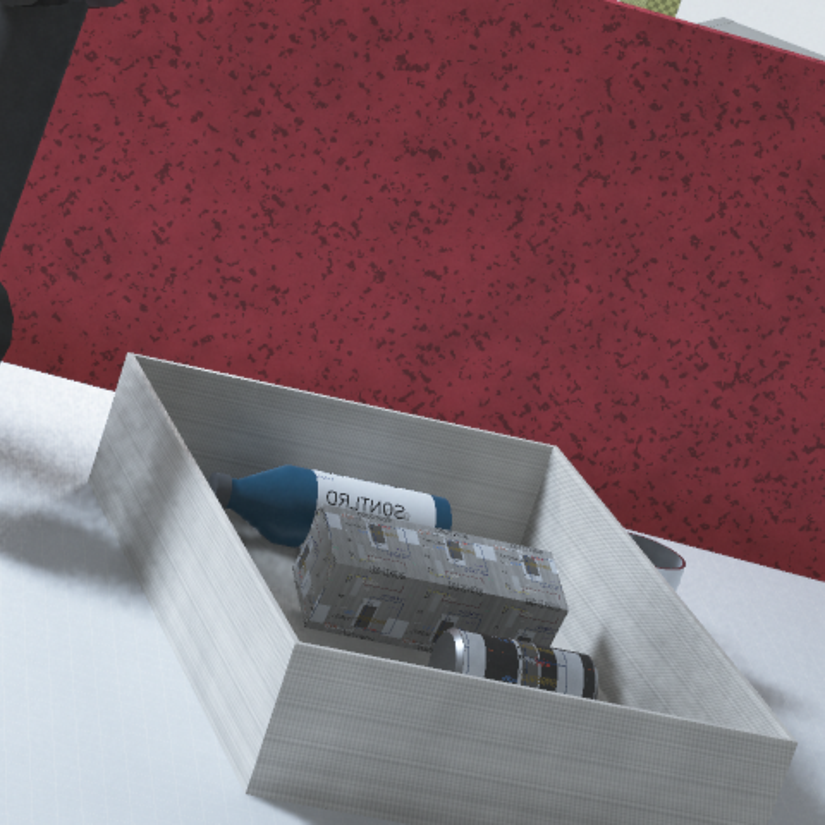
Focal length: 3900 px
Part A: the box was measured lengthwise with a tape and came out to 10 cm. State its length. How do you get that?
True size ≈ 10.0 cm (from the question)
Answer: 10.0 cm
